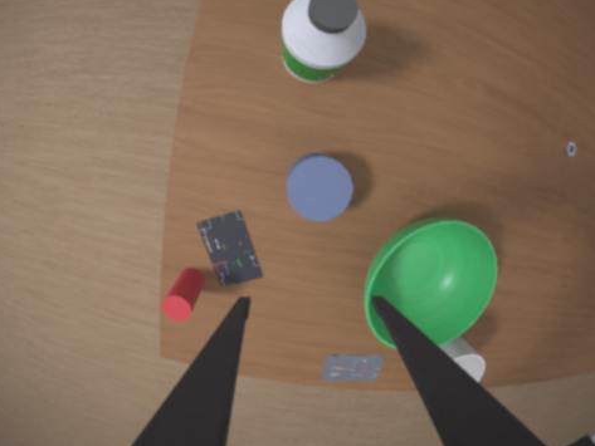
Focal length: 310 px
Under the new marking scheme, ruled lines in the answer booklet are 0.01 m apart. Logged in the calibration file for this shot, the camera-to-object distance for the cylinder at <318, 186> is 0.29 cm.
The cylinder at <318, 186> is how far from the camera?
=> I think there's been a mix-up: it looks like 0.292 m, not 0.29 cm.
